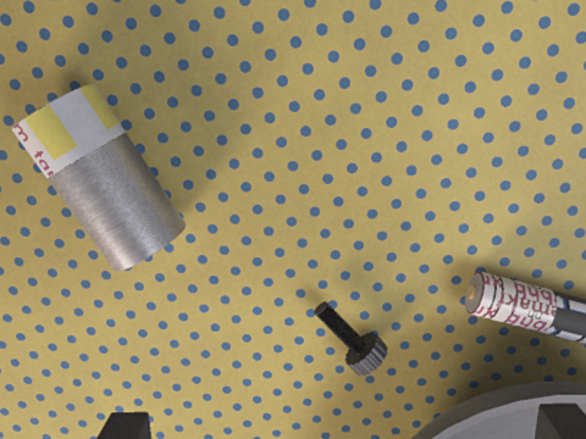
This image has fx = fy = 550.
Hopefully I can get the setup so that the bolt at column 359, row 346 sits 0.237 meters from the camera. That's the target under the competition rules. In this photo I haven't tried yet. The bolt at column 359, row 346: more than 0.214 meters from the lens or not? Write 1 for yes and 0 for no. 0
